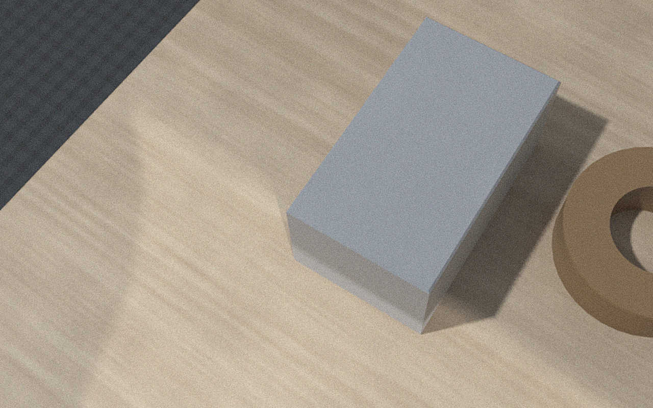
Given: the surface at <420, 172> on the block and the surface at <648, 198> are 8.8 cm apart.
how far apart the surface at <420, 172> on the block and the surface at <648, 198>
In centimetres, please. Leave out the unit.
8.8
